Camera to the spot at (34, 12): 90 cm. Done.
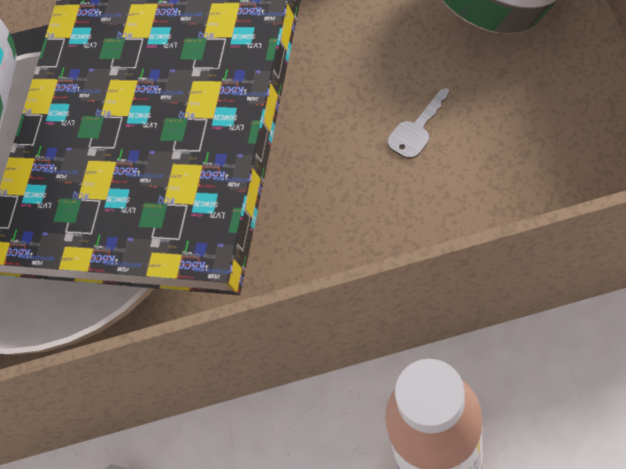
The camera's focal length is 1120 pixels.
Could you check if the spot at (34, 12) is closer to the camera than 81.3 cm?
No
